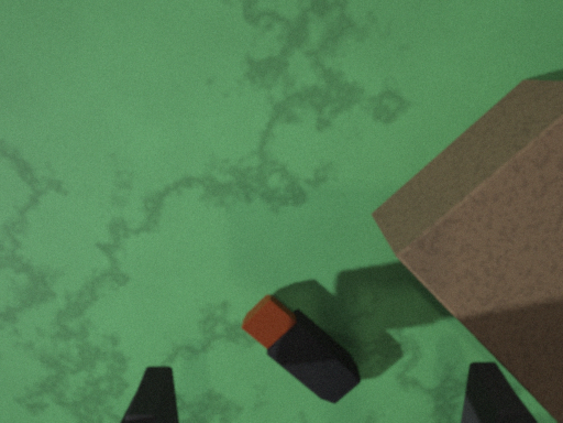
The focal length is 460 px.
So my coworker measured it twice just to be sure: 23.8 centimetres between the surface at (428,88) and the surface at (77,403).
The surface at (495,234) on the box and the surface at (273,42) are 11.6 centimetres apart.
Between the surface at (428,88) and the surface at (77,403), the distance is 23.8 centimetres.
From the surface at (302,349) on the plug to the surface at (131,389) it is 9.8 centimetres.
